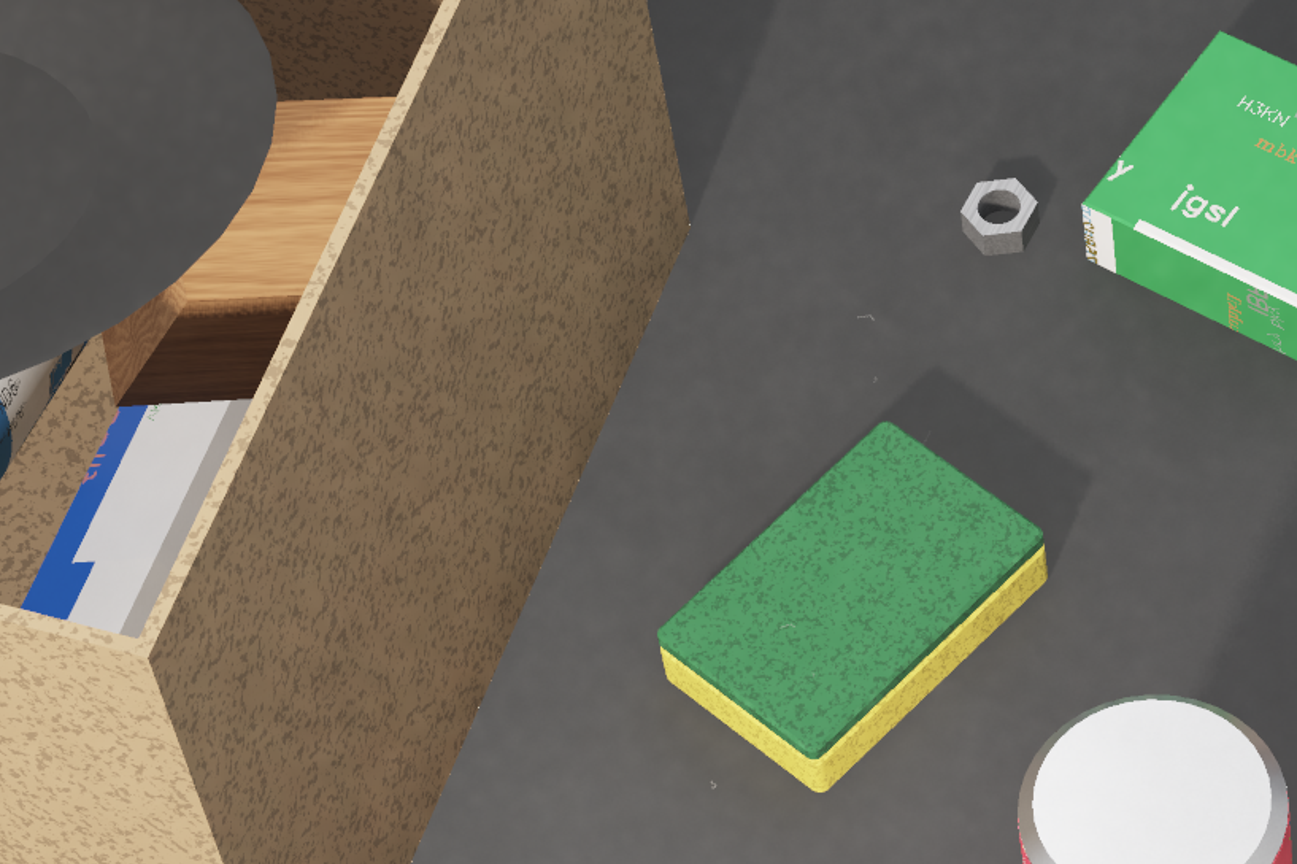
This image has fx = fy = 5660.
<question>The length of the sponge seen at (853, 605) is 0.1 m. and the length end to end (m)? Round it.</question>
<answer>0.1 m end to end.</answer>
